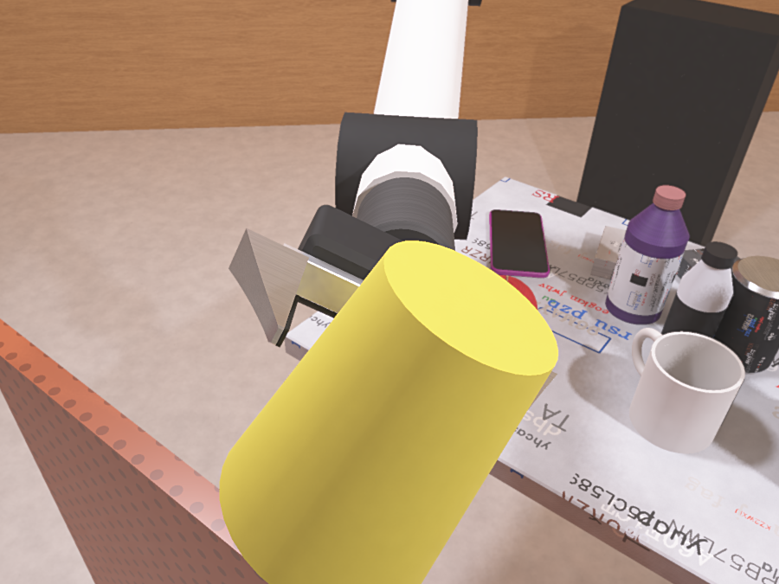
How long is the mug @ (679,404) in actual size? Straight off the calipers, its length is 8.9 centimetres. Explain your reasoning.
True size ≈ 8.9 cm, as given
There's nothing to calculate: the length is 8.9 cm.
